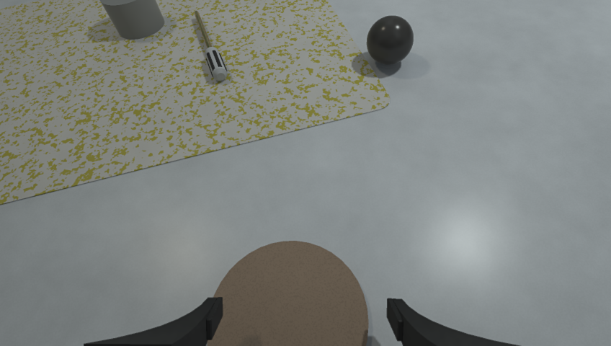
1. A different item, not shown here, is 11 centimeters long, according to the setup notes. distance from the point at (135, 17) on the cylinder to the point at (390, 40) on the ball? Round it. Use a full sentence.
The Euclidean distance from the point at (135, 17) on the cylinder to the point at (390, 40) on the ball measures 26 centimeters.
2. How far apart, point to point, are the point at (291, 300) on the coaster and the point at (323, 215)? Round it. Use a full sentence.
The distance from the point at (291, 300) on the coaster to the point at (323, 215) is 6 centimeters.
